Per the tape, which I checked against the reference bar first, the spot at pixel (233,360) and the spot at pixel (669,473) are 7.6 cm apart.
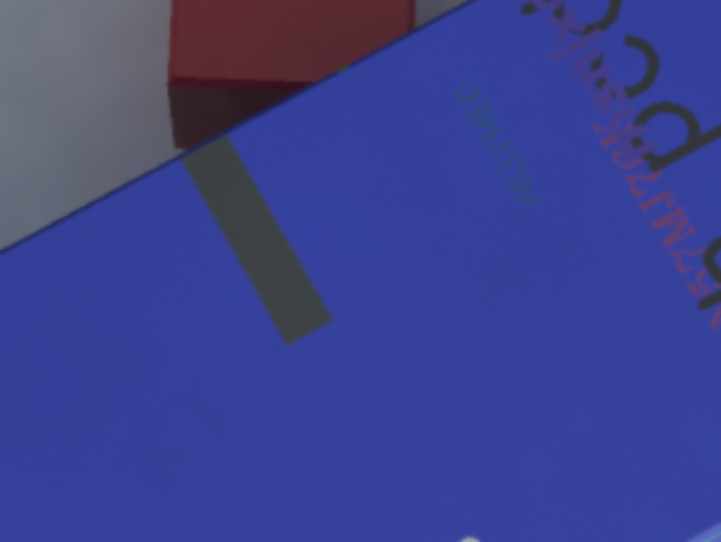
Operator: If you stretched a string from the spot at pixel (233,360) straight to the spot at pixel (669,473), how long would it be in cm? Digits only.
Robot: 7.6
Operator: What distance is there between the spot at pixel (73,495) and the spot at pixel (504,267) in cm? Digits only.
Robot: 8.3
